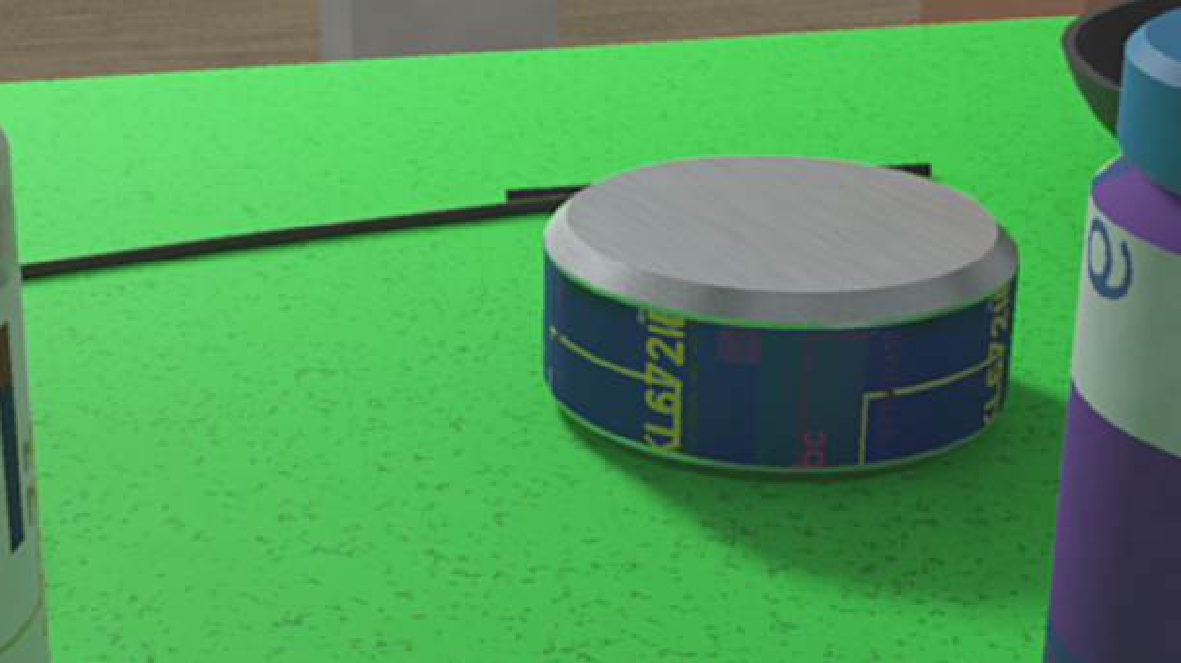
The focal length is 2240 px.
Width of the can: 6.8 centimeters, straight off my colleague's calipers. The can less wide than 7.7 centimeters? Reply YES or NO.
YES.
